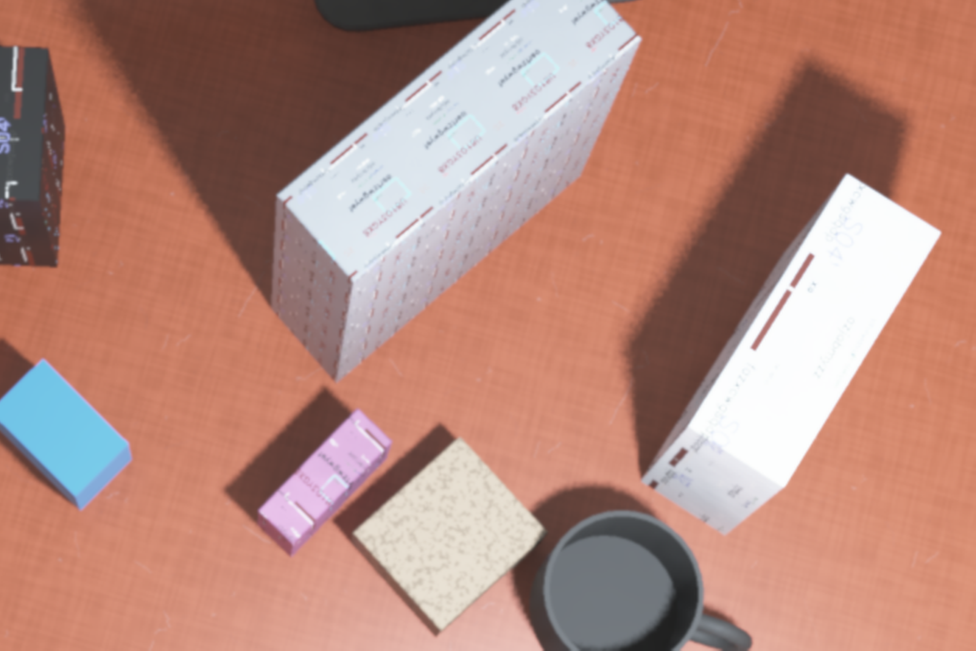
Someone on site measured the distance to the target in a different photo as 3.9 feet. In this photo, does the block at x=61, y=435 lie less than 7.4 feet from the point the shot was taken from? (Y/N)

Y

